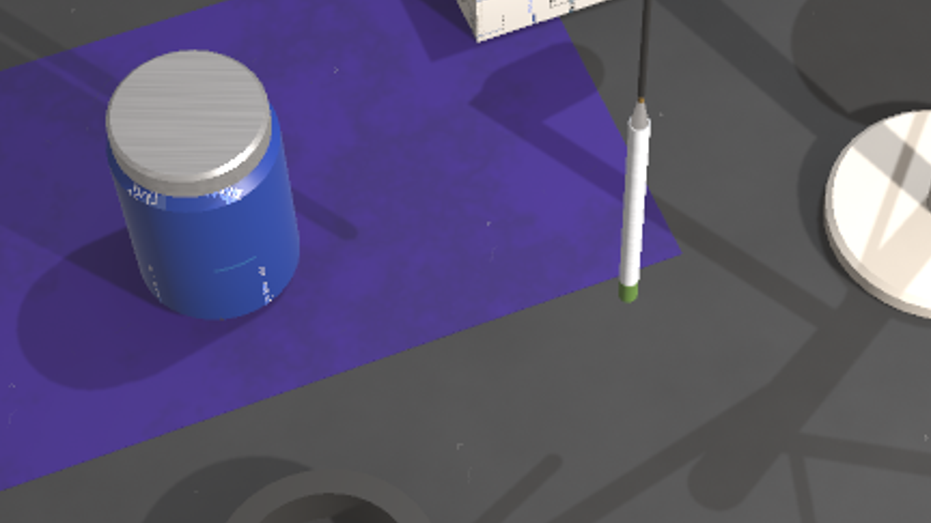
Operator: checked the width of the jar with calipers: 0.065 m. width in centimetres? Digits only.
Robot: 6.5
